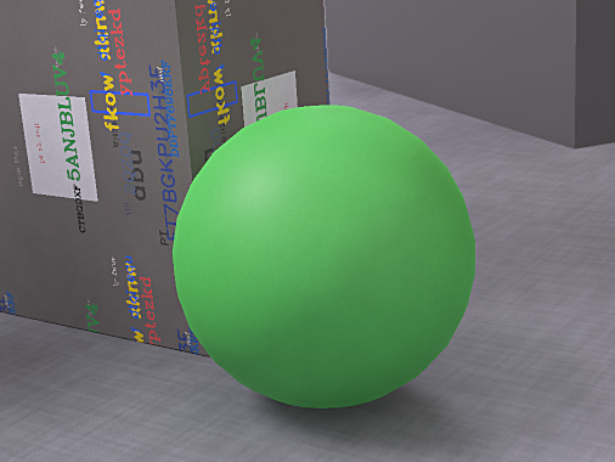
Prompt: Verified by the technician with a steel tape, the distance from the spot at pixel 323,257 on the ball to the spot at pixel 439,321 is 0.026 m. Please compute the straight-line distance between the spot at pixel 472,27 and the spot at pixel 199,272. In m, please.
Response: ~0.286 m

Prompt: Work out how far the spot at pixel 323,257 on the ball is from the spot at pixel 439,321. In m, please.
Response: 0.026 m

